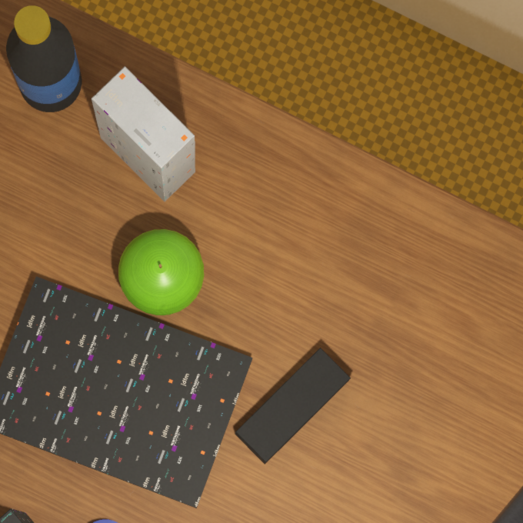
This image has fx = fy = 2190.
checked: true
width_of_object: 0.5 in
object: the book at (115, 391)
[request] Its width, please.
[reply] About 0.5 feet, going by the photo. Is 0.5 in a typo?
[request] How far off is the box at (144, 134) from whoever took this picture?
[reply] Approximately 6.2 feet
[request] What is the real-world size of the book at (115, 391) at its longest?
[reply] Approximately 0.7 feet
